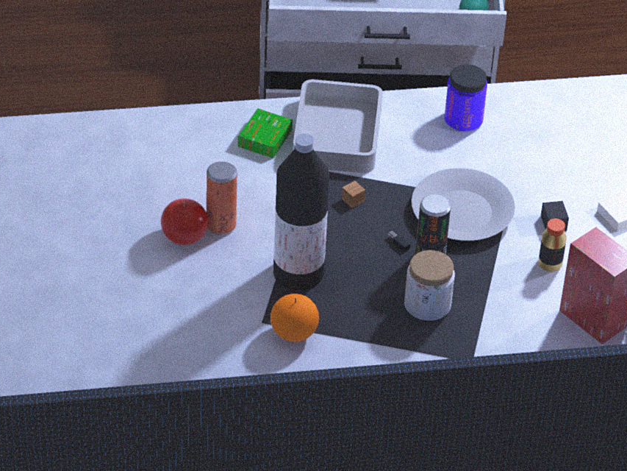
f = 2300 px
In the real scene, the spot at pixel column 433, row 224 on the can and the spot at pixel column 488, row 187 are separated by 0.8 ft, point to point.
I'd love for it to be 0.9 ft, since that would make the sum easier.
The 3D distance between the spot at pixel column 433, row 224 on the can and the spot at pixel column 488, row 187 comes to 0.8 ft.
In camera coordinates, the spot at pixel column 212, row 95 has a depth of 17.9 ft.
